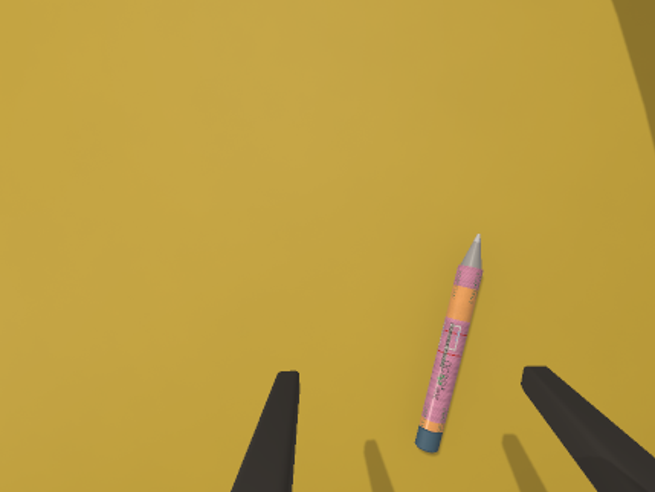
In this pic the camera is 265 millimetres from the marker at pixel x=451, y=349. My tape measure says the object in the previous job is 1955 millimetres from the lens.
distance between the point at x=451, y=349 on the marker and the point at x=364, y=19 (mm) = 228
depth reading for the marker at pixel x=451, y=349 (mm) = 265
